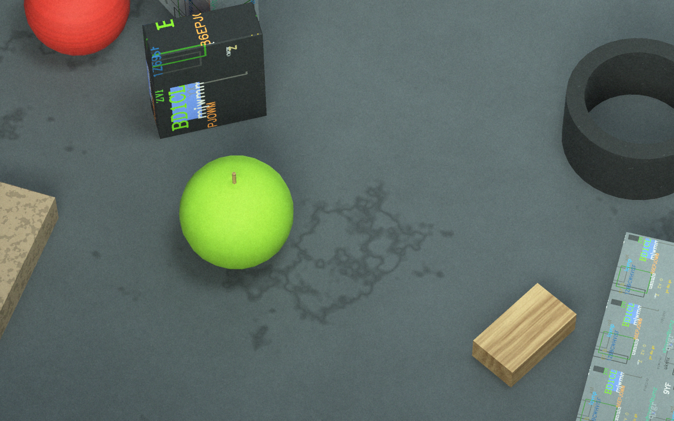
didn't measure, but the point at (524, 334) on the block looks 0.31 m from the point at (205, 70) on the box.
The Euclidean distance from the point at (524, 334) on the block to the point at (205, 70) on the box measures 0.28 m.
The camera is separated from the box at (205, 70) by 1.78 m.
